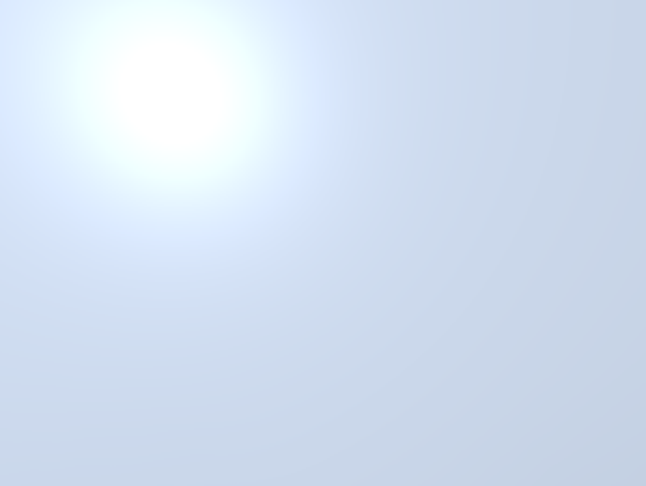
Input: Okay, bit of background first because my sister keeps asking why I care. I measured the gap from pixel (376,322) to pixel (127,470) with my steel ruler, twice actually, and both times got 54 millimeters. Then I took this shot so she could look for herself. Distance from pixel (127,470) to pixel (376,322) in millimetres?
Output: 54 millimeters
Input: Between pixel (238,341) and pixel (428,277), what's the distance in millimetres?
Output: 36 millimeters
